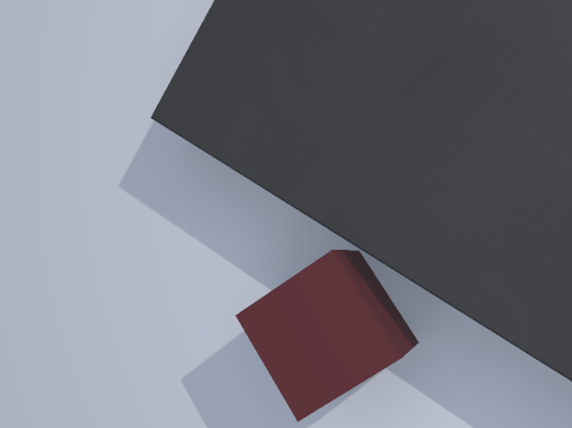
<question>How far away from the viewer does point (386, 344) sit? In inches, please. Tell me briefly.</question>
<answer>Measured from the camera, point (386, 344) is 9.5 in away.</answer>
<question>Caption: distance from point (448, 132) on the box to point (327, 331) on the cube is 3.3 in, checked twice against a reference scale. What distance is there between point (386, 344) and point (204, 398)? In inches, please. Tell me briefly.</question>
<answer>A string stretched from point (386, 344) to point (204, 398) would measure 4.2 in.</answer>
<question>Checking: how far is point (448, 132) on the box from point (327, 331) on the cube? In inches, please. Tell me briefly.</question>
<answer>Straight-line distance, point (448, 132) on the box to point (327, 331) on the cube: 3.3 in.</answer>
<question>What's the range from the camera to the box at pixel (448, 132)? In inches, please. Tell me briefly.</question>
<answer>The box at pixel (448, 132) sits 9.7 in from the camera.</answer>
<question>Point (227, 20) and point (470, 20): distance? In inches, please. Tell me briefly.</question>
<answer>Measured point to point, point (227, 20) and point (470, 20) are 3.7 in apart.</answer>
